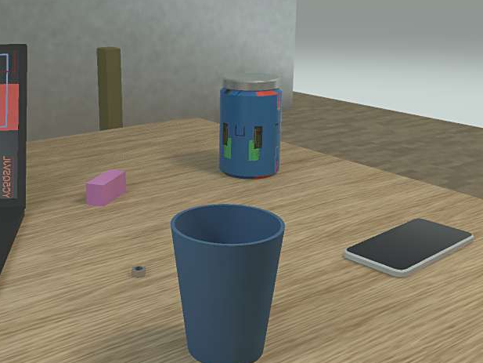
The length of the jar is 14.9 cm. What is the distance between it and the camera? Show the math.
Real span = 14.9 cm (from the question)
Endpoints: (248, 179), (251, 73)
Apparent span = sqrt((251 - 248)^2 + (179 - 73)^2) = 106 px
Focal length: about 660 px
Depth = focal length * real span / apparent span = 660 * 14.9 / 106 = 92.8 cm
